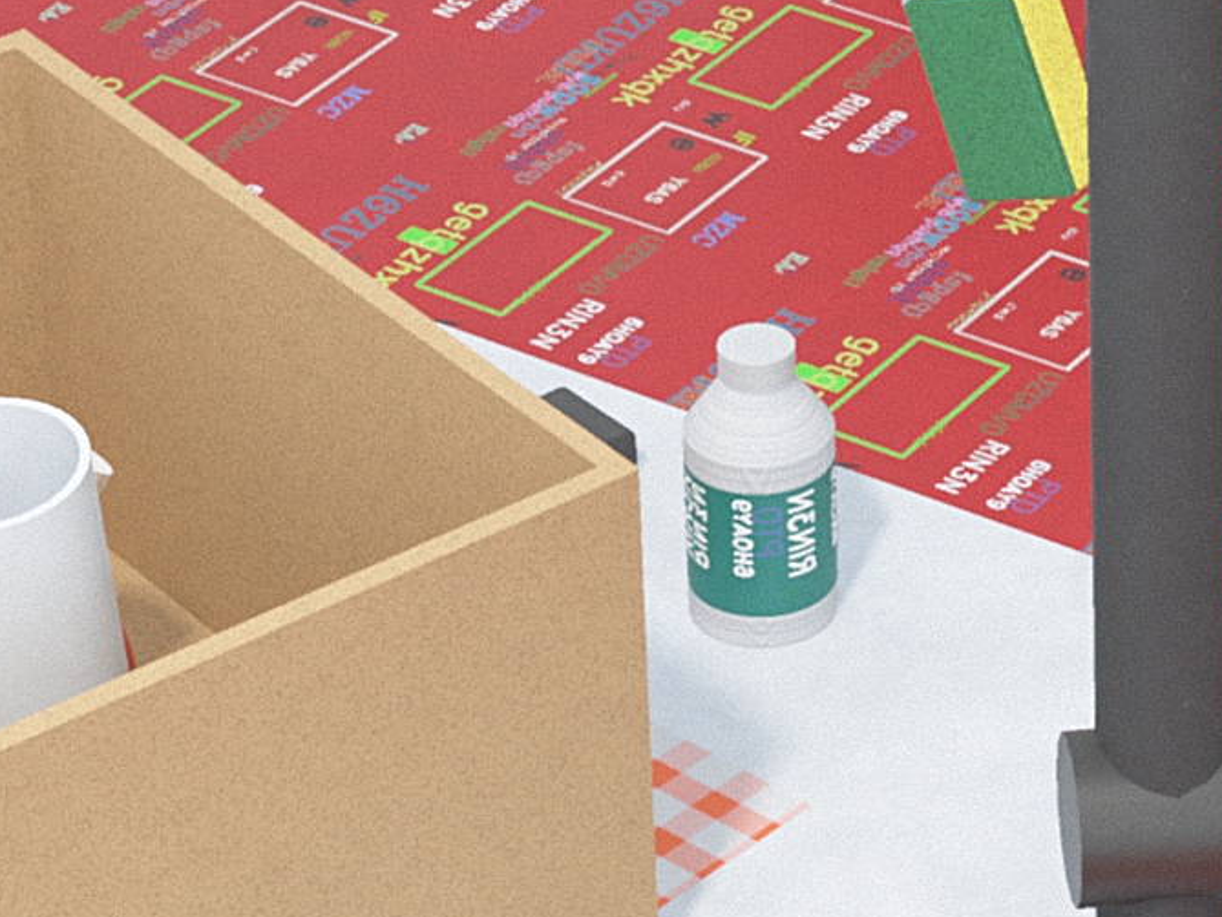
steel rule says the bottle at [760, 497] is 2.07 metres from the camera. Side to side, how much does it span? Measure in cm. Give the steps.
Distance from the camera = 207.0 cm (given)
Endpoints: (683, 488), (835, 483)
Apparent size = √((835 − 683)² + (488 − 483)²) = 152 px
Focal length ≈ 6450 px
Actual size = distance from the camera × apparent size / focal length = 207.0 × 152 / 6450 = 4.9 cm
